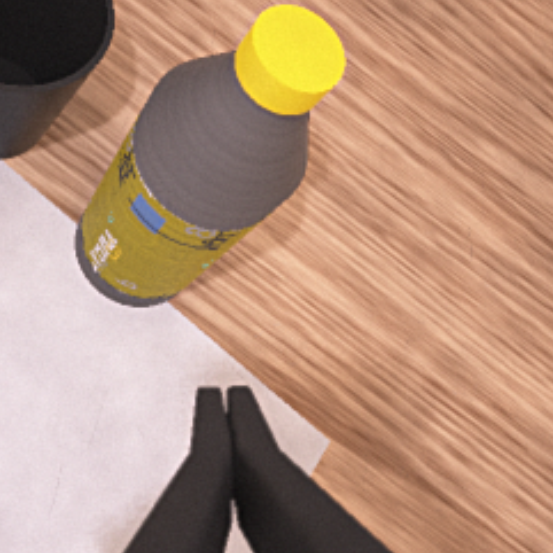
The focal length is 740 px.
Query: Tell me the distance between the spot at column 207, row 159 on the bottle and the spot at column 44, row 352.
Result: 13.9 centimetres
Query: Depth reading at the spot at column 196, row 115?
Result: 23.4 centimetres
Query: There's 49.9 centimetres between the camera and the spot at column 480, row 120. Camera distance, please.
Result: 49.9 centimetres
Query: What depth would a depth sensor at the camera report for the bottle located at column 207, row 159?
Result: 23.7 centimetres
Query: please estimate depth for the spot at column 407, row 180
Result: 45.5 centimetres
